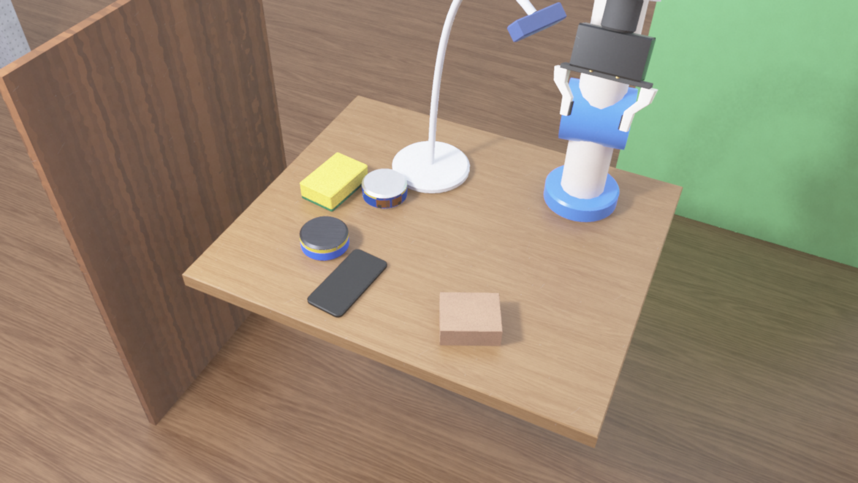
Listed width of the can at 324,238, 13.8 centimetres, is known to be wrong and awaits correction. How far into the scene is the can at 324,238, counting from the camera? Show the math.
Real span ≈ 8.3 cm
Edge pixels: (299, 238), (348, 238)
Span in pixels = 348 - 299 = 49 px
Focal length ≈ 740 px
Depth = focal length * real span / span in pixels = 740 * 8.3 / 49 = 125.3 cm
